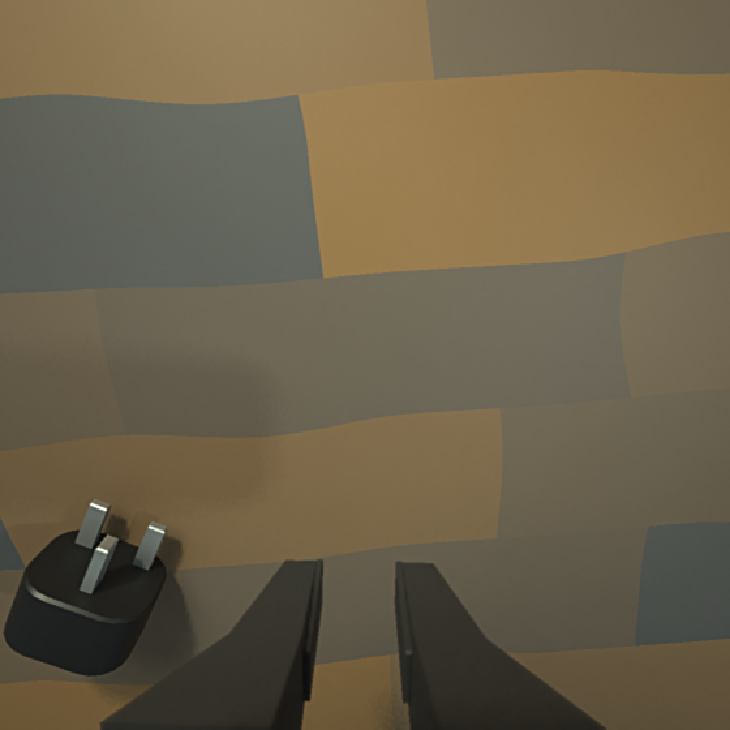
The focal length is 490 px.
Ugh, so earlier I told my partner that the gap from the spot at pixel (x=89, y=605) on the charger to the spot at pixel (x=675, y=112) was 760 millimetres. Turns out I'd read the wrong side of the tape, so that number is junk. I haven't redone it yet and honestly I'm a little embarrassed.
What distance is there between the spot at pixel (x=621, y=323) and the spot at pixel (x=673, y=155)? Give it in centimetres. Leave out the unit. 5.8
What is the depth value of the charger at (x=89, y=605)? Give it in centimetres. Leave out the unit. 16.1
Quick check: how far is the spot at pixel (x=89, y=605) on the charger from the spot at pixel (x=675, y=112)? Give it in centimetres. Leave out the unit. 25.2
